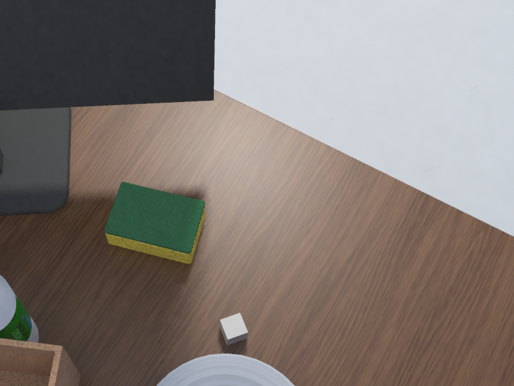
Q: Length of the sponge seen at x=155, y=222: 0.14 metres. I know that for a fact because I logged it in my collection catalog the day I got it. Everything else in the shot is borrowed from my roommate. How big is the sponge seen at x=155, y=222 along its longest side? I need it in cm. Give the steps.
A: Real size = 14.0 cm, as given
Answer: 14.0 cm
